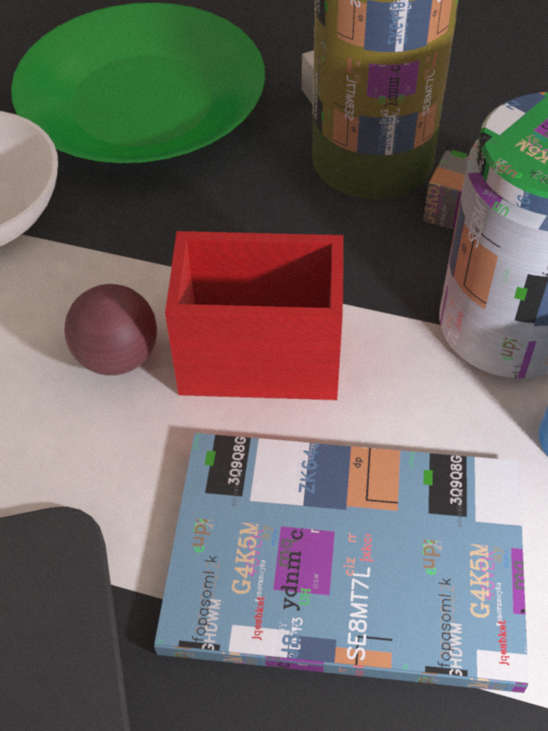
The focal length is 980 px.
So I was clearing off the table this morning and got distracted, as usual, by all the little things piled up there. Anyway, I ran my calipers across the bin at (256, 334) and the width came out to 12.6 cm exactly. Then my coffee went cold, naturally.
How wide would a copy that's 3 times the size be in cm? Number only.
37.8
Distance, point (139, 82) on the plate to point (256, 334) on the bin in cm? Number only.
41.9
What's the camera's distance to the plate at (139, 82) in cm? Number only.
100.9
